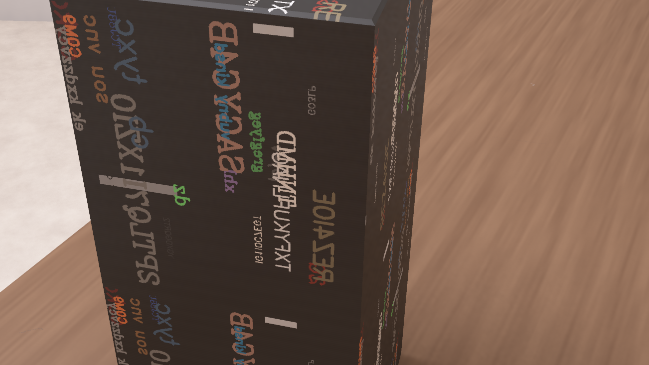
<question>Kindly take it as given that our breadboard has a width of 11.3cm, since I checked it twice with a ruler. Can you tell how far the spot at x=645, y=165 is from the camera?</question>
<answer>43.8cm</answer>
